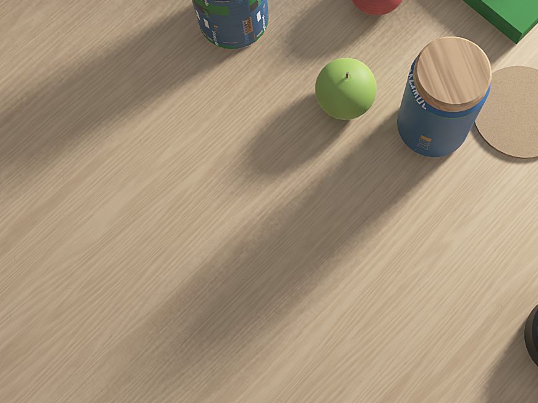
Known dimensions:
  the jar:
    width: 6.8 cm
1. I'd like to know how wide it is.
6.8 cm
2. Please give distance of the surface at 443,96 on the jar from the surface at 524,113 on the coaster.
about 16.5 cm
